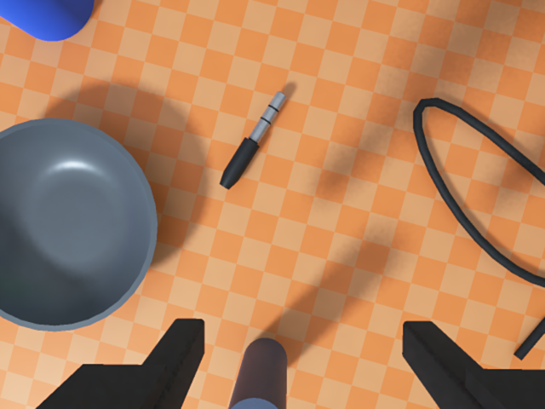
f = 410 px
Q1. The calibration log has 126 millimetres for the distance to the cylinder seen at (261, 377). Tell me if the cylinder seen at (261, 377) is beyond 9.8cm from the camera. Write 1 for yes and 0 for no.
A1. 1

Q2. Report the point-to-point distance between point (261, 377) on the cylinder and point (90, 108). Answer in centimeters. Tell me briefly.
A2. Straight line: 11.9cm.

